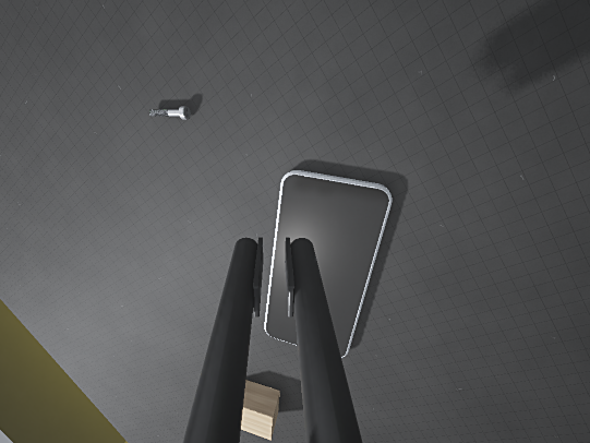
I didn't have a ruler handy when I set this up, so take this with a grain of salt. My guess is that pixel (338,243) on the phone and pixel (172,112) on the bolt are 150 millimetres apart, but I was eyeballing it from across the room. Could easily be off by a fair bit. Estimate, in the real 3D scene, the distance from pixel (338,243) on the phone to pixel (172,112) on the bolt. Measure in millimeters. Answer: Roughly 157 millimetres.
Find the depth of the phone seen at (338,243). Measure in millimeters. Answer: Roughly 189 millimetres.
